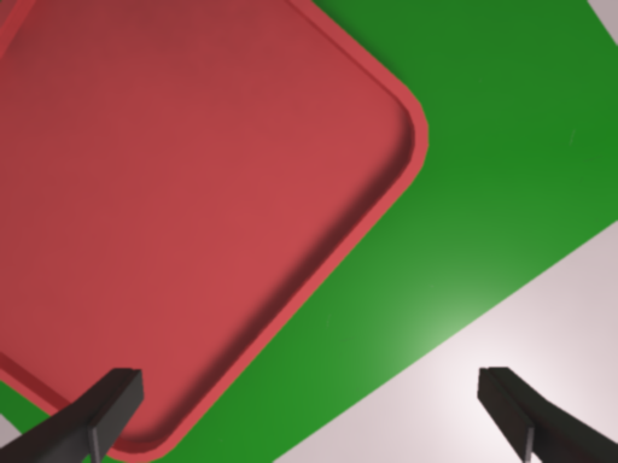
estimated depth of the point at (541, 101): 21.1 centimetres
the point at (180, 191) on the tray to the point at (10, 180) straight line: 10.2 centimetres
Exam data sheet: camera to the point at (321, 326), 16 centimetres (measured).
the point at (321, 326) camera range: 16 centimetres
